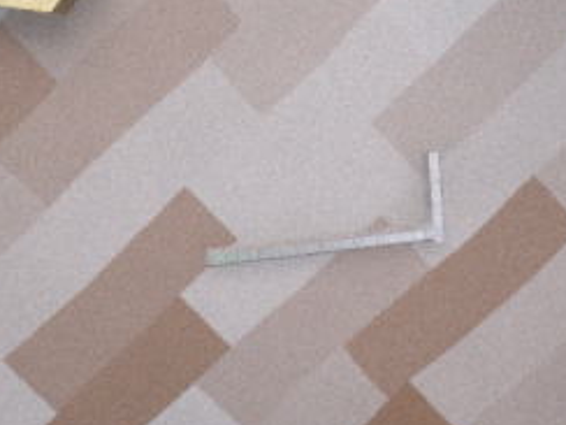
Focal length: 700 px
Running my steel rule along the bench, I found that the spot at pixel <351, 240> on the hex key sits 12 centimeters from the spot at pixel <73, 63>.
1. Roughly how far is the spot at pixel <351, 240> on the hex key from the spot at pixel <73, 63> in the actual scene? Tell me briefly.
The answer is 12 centimeters.
